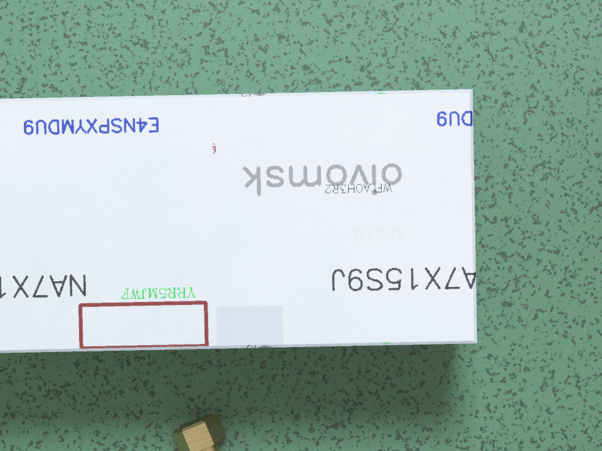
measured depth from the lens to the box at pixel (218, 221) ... 52.1 centimetres.
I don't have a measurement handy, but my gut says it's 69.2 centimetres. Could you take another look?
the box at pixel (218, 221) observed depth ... 52.1 centimetres.
